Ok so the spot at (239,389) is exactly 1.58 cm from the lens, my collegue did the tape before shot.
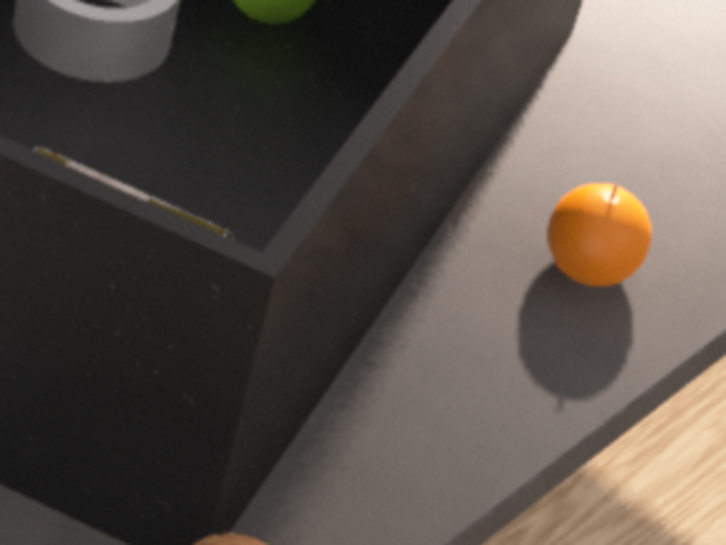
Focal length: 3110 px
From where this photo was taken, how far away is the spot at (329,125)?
About 1.99 meters
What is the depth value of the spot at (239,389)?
About 1.58 meters, going by the photo. Is 1.58 cm a typo?
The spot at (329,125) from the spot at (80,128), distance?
About 0.16 meters
